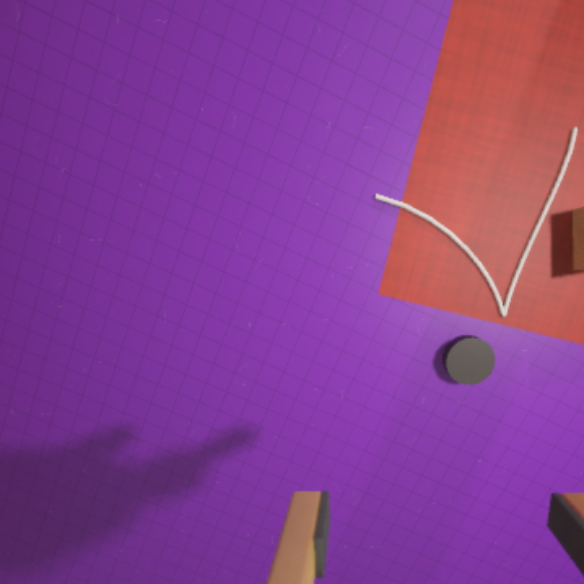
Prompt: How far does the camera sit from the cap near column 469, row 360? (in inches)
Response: 11.6 inches

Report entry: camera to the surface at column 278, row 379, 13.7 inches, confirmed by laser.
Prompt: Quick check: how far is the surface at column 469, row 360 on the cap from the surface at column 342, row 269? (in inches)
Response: 5.6 inches

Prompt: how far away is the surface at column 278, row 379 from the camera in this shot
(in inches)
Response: 13.7 inches

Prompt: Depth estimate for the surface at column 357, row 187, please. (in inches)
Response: 12.8 inches

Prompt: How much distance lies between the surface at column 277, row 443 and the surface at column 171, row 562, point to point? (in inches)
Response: 7.5 inches

